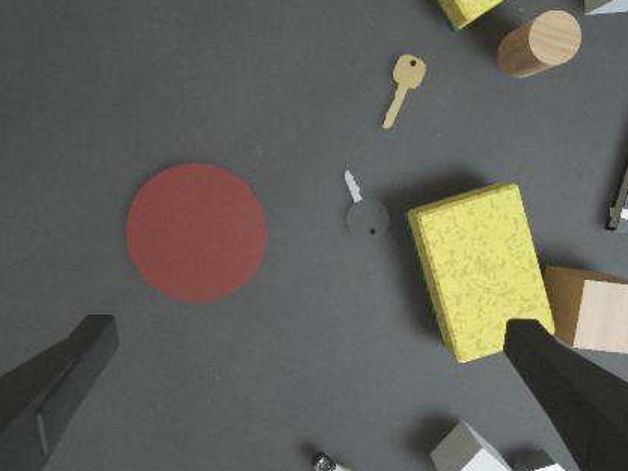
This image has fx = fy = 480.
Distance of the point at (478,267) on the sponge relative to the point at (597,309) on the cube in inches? 2.8
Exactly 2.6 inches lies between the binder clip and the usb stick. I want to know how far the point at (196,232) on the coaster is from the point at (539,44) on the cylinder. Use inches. 8.9
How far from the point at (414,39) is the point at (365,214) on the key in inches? 4.5
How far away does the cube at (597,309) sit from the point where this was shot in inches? 11.2
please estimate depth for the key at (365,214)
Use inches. 12
